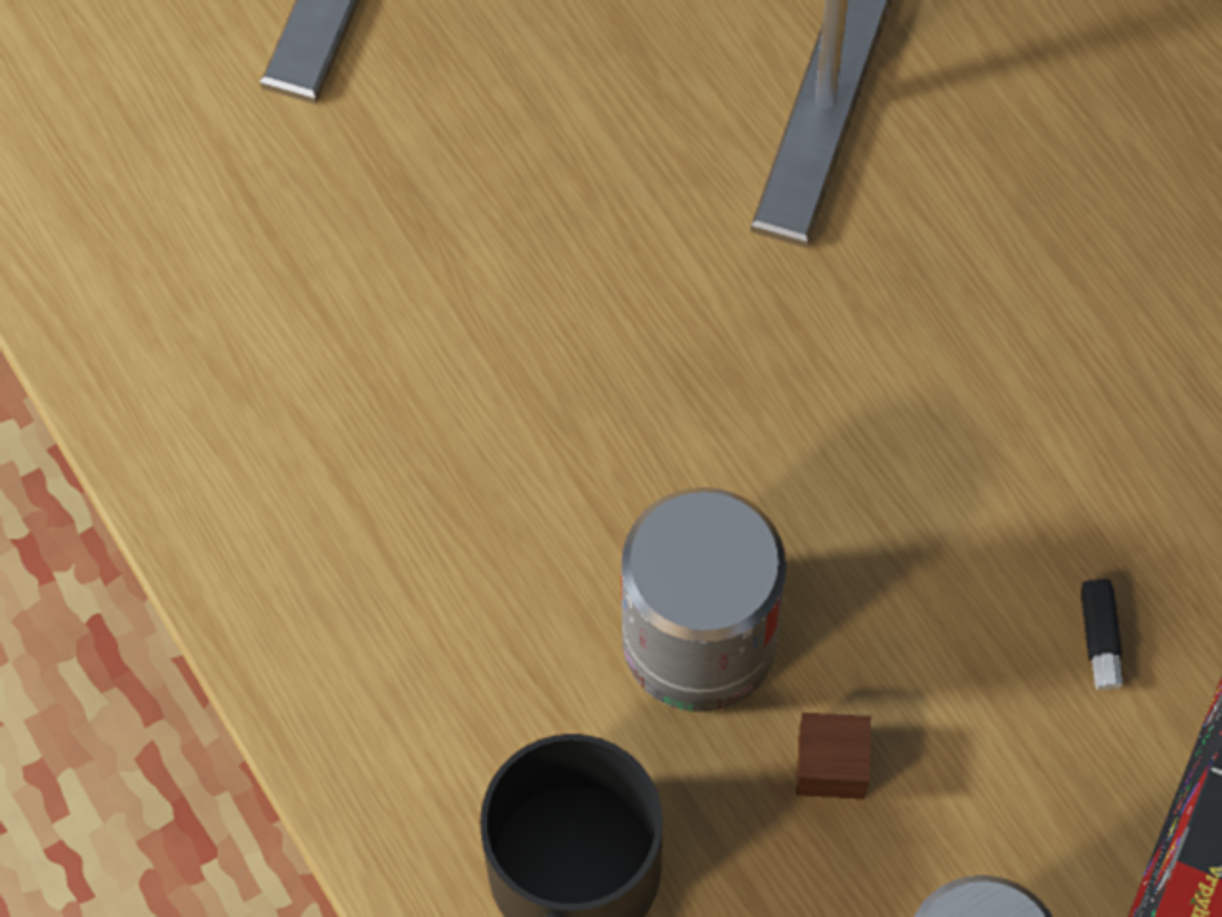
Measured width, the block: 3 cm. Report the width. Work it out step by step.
True span ≈ 3.0 cm (given)
There's nothing to calculate: the width is 3.0 cm.
